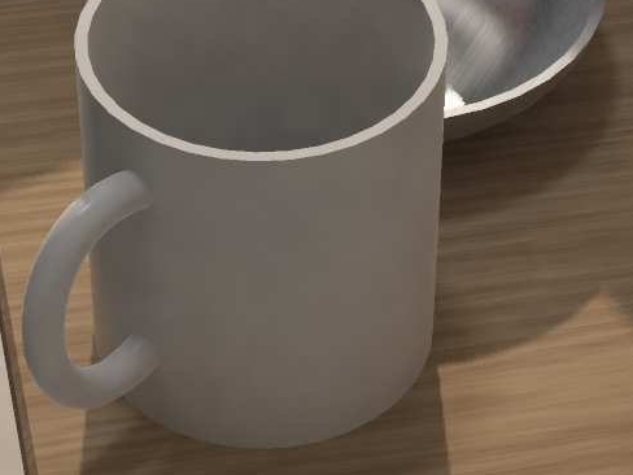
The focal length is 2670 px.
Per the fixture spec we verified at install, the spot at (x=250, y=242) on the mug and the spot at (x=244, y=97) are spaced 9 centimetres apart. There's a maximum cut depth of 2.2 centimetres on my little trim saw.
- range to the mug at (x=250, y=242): 62 centimetres
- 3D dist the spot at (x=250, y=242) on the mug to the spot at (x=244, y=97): 9 centimetres
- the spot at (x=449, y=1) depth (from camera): 80 centimetres
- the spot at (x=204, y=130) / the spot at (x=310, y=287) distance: 9 centimetres
